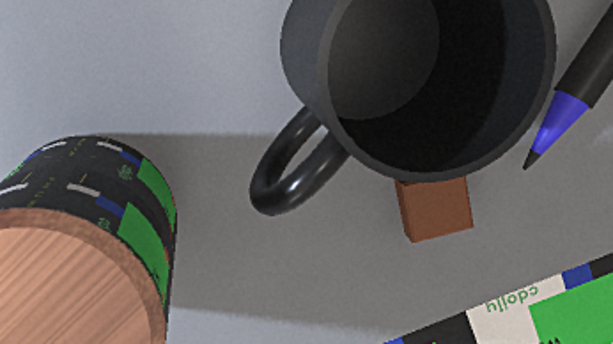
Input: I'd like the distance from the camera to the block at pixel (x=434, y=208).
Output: 0.294 metres, roughly.
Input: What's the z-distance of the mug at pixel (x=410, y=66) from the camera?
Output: The depth is 0.289 metres.
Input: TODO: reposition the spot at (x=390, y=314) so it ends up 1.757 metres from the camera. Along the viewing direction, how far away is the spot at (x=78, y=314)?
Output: It's about 0.183 metres away.
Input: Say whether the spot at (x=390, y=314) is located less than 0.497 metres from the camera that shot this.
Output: Yes
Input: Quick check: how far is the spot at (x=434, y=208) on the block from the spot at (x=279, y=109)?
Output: I'd say 0.076 metres.
